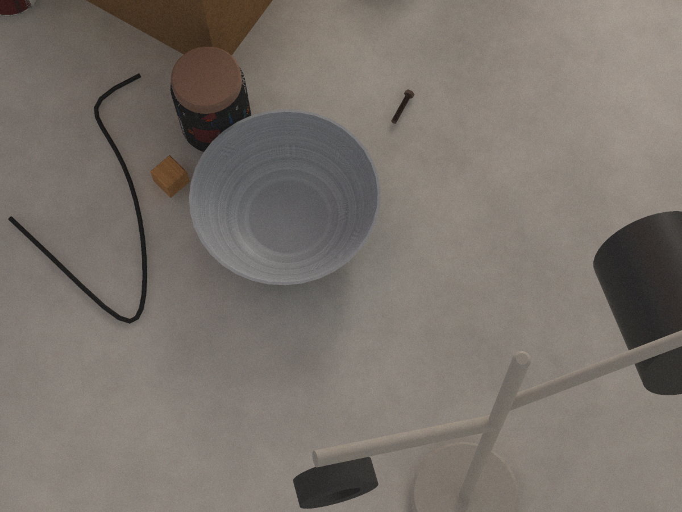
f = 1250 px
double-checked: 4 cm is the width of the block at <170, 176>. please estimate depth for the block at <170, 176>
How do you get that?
Actual span = 4.0 cm (from the question)
Edges: (158, 186), (181, 166)
Span in the image = sqrt((181 - 158)**2 + (186 - 166)**2) = 30 px
Distance from the camera = focal length * actual span / span in the image = 1250 * 4.0 / 30 = 166.7 cm
